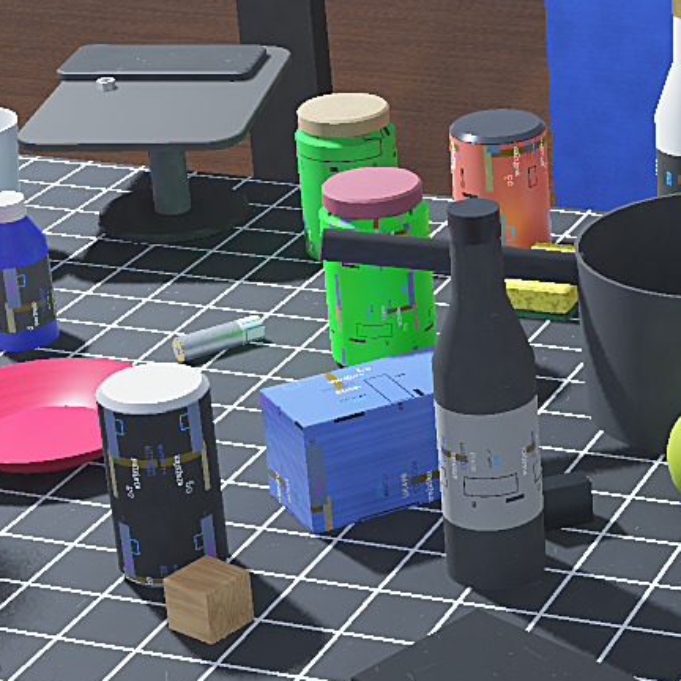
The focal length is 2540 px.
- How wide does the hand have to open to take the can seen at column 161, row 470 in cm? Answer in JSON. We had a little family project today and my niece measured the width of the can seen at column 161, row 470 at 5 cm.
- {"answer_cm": 5}
